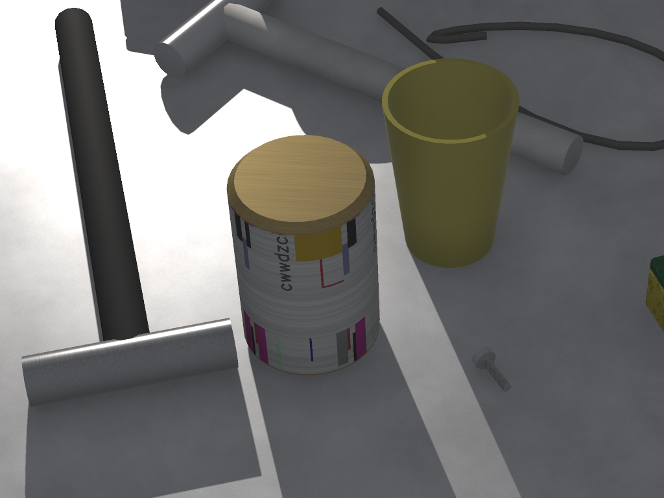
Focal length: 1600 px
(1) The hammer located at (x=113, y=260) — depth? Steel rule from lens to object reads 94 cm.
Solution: 94 cm
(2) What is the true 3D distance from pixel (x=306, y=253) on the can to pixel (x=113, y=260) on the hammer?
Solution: approximately 16 cm
